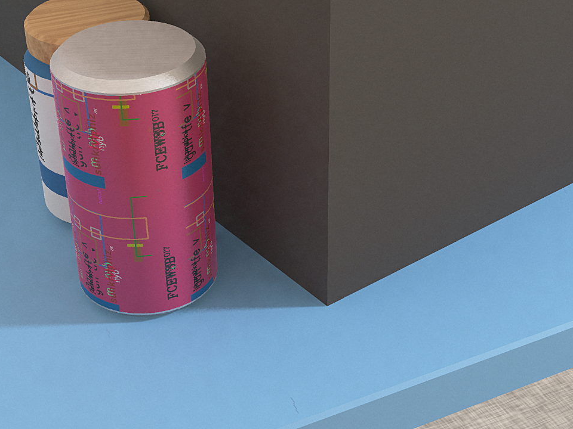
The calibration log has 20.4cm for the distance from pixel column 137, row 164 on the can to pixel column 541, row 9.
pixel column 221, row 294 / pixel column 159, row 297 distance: 3.5cm
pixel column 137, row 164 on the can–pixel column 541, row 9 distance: 20.4cm
